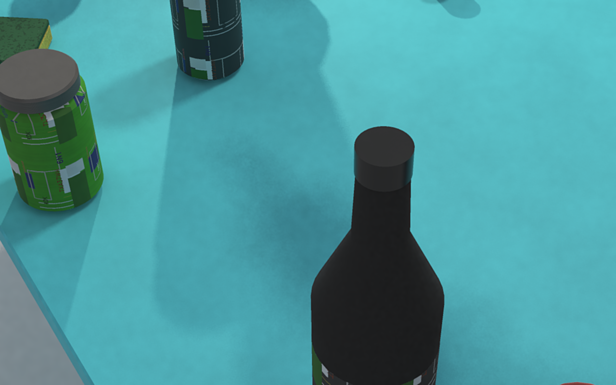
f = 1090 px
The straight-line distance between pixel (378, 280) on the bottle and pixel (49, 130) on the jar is 386 millimetres.
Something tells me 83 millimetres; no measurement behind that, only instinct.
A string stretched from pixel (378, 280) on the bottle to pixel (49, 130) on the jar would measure 386 millimetres.
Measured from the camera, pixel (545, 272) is 878 millimetres away.
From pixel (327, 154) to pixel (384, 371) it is 396 millimetres.
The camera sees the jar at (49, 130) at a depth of 866 millimetres.
